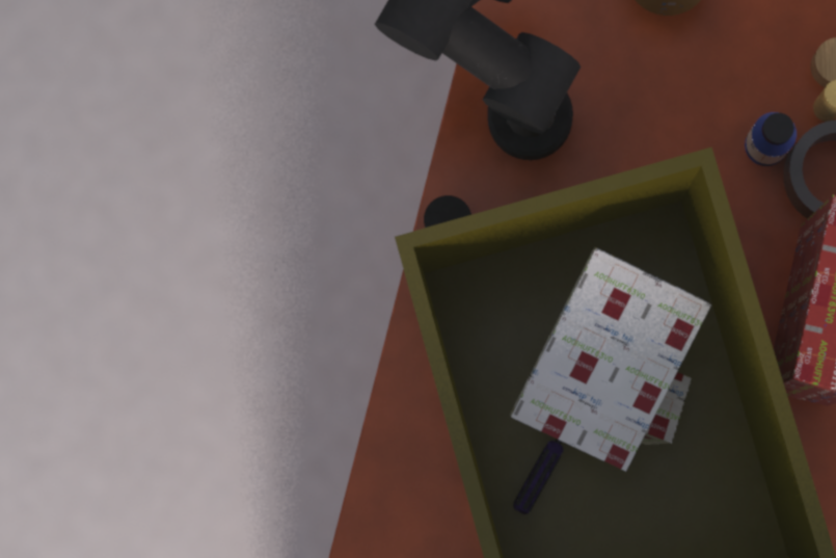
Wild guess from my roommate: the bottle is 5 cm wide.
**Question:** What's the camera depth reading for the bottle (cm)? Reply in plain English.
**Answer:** Around 191 cm.

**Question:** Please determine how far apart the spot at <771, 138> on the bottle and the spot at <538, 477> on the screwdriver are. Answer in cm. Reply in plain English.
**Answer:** Straight line: 40 cm.

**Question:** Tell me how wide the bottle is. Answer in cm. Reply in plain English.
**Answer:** Around 4 cm, I'd say.

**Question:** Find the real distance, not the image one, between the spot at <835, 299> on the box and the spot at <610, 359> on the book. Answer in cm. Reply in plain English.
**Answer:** They're about 22 cm apart.

